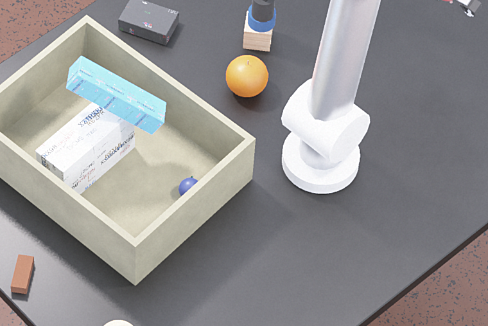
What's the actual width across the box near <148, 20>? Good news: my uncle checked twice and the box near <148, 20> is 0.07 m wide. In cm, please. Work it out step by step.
Real size ≈ 7.0 cm (from the question)
No estimate is needed, so the answer is 7.0 cm.
